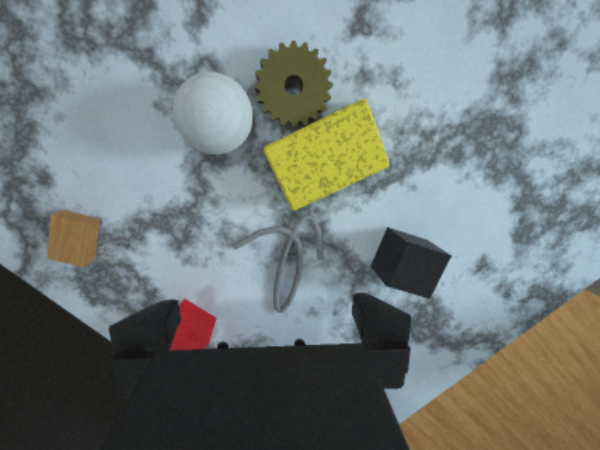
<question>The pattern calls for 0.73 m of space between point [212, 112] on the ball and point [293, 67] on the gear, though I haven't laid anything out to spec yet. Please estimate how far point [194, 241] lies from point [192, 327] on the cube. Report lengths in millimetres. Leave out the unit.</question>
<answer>77</answer>
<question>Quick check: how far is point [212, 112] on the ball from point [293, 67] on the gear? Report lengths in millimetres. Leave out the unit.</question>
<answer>76</answer>
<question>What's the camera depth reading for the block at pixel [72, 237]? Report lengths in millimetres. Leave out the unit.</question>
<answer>237</answer>
